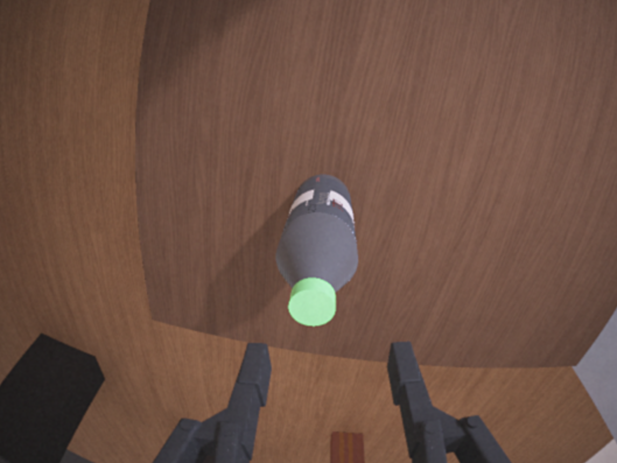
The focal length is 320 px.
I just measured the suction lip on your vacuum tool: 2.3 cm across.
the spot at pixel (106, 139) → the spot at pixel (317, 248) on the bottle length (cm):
121.5
